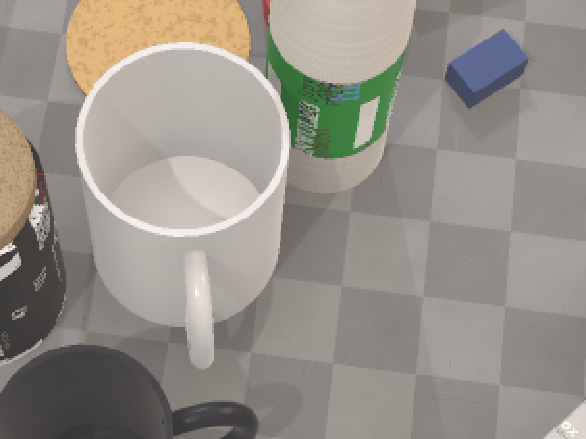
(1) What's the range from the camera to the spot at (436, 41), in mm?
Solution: 852 mm
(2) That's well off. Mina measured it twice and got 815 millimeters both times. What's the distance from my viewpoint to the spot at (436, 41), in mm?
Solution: 815 mm
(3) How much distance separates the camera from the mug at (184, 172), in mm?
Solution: 779 mm
